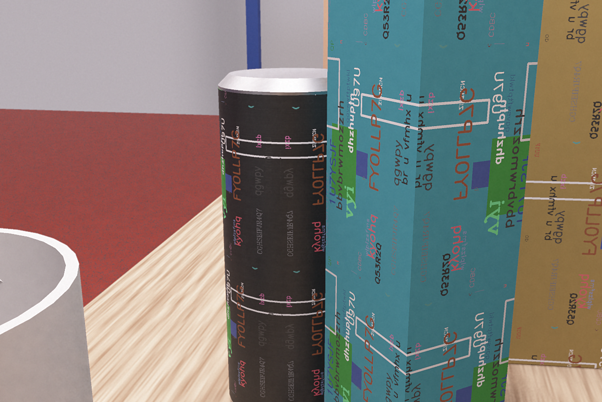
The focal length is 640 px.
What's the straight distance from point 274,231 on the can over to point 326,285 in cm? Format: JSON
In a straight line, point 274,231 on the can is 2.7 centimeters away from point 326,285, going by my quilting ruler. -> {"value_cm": 2.7}
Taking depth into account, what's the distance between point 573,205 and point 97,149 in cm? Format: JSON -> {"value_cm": 383.9}
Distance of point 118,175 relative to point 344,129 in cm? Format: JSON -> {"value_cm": 319.2}
